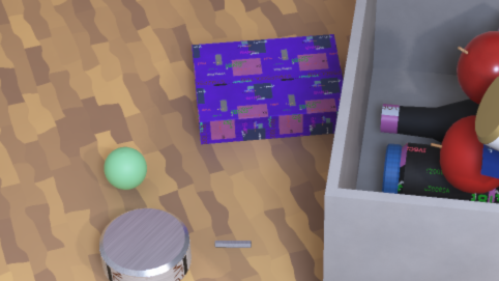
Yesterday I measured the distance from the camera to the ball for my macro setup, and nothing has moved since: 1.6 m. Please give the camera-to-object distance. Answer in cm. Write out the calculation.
Depth = 160.0 cm (given)
So the depth is 160.0 cm.
